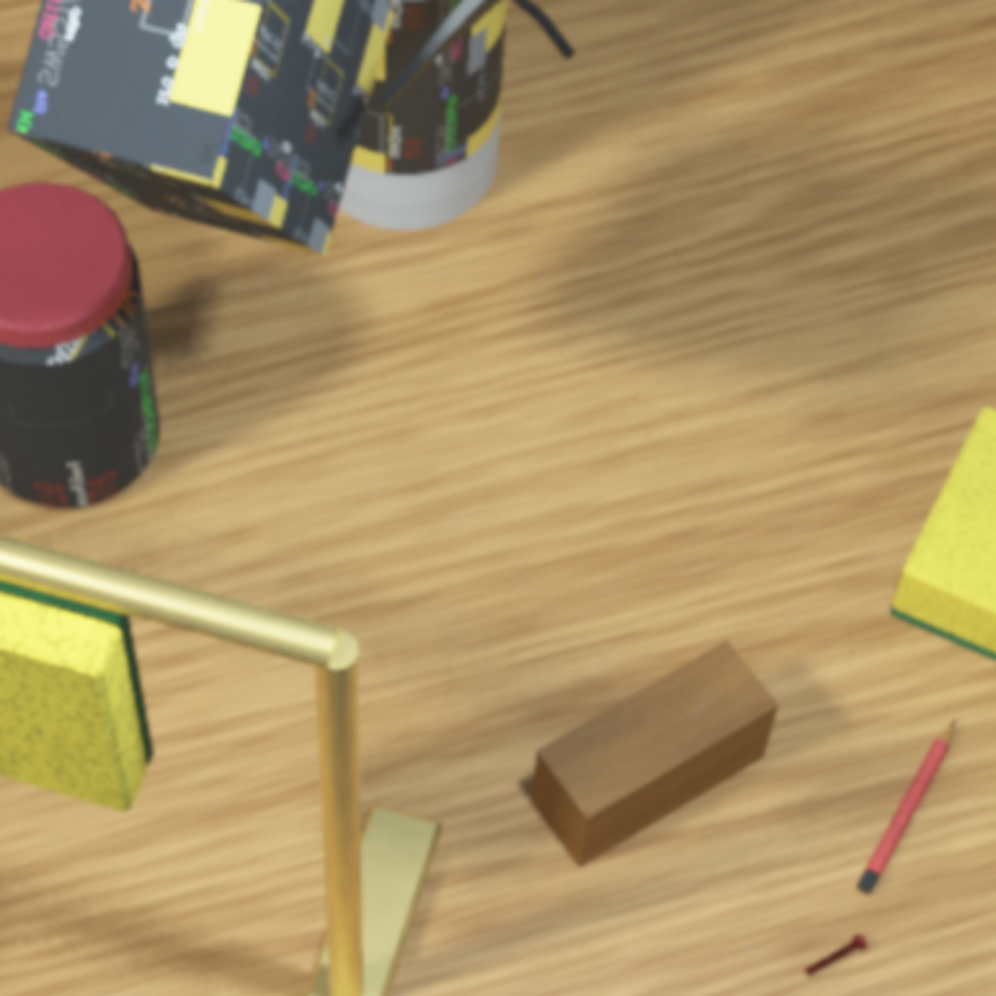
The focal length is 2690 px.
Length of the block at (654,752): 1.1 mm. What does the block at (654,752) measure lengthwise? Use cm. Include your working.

1.1 mm can't be right, so I'll go by the picture.
Distance: about 107.5 cm
Edges: (544, 817), (763, 686)
Apparent span = sqrt((763 - 544)^2 + (817 - 686)^2) = 255 px
Real span = distance * apparent span / focal length = 107.5 * 255 / 2690 = 10.2 cm
